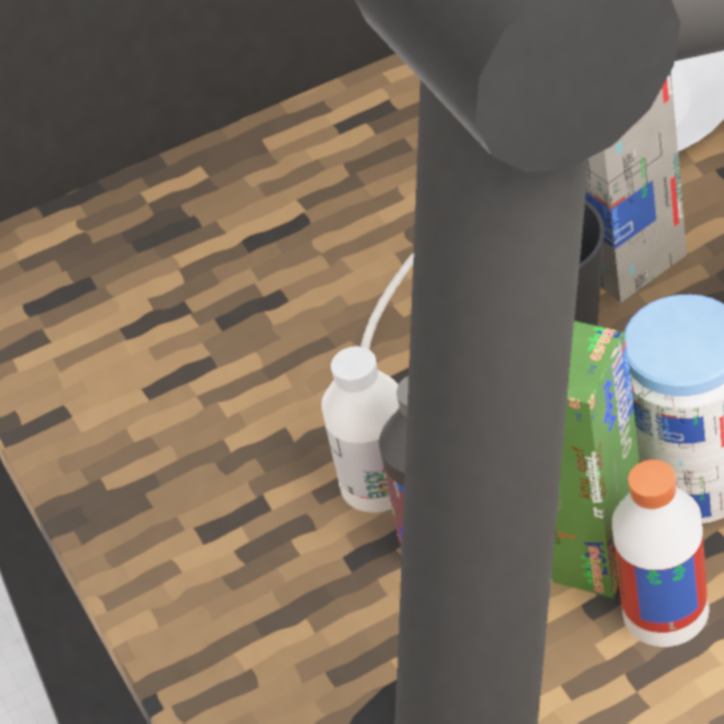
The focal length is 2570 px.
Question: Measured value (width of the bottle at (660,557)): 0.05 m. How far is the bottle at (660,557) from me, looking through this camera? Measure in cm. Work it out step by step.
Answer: Physical size ≈ 5.0 cm, as given
Opposite edges: (616, 557), (703, 549)
Apparent size = √((703 - 616)² + (557 - 549)²) = 87 px
Depth = focal length · physical size / apparent size = 2570 · 5.0 / 87 = 147.7 cm
